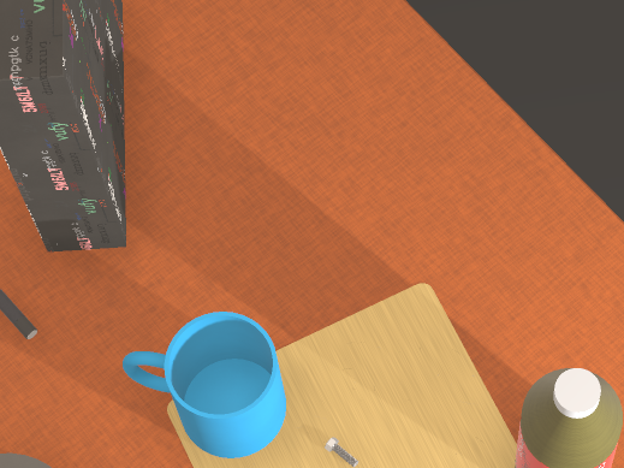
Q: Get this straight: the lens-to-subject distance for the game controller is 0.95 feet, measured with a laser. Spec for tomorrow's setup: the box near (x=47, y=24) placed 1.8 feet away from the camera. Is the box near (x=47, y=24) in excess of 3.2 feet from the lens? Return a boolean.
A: True
